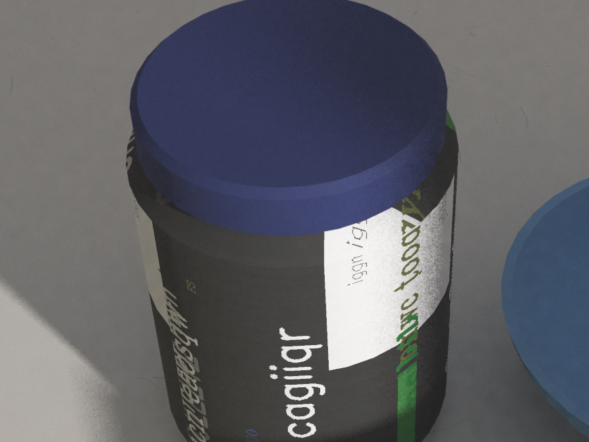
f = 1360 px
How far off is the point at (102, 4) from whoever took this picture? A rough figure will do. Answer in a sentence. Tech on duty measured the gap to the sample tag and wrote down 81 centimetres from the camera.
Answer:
The point at (102, 4) has a depth from the camera of 54 centimetres.
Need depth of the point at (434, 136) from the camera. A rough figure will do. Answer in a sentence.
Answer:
Along the camera's viewing axis, the point at (434, 136) is 31 centimetres out.
